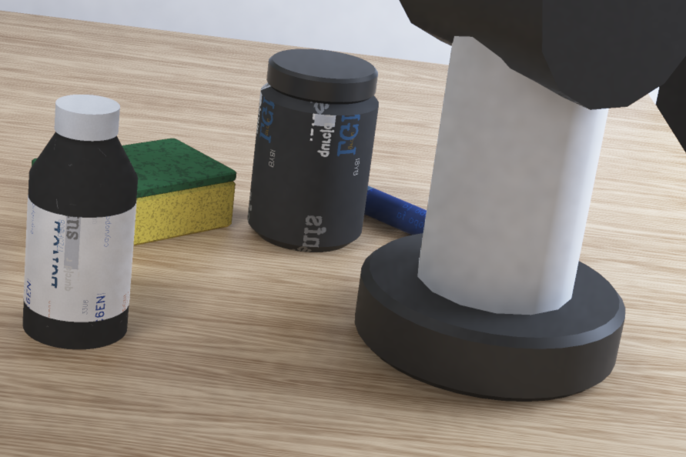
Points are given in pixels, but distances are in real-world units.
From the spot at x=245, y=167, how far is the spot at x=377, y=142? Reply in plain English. Around 124 mm.
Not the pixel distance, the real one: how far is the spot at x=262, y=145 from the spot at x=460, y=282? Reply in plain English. Around 176 mm.
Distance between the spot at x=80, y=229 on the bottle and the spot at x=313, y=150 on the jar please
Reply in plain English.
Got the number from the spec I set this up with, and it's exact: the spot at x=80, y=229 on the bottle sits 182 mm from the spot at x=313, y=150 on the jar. 182 mm, going by the figure you gave.
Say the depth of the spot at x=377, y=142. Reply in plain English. It's 1054 mm away.
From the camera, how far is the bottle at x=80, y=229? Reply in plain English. 679 mm from the camera.
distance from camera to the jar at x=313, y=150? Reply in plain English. Depth: 820 mm.
